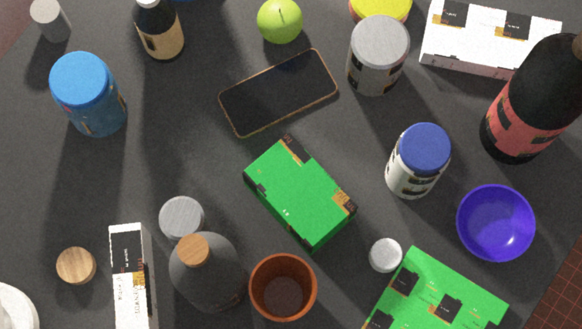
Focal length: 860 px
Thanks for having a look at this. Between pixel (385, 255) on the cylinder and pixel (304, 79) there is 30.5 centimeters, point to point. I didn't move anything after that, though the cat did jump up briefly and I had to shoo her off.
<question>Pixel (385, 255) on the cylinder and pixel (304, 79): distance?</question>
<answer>Based on your figure, 30.5 centimeters.</answer>
